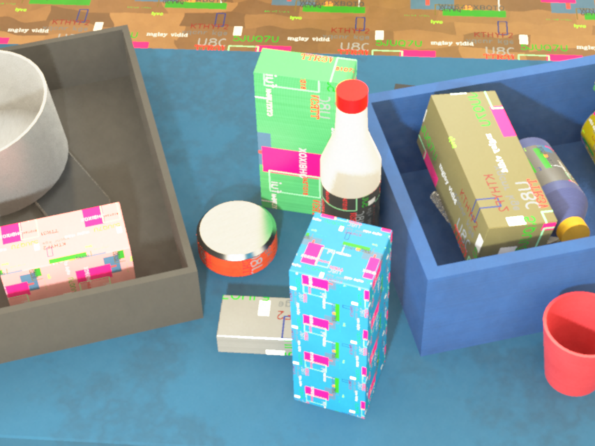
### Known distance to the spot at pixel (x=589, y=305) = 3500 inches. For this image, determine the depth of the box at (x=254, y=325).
That's 47.5 inches.

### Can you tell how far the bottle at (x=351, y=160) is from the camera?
46.1 inches or so.

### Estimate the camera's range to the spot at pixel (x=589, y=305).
It looks closer to 45.9 inches, so I'd double-check that 3500 inches.

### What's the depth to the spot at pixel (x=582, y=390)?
45.9 inches or so.

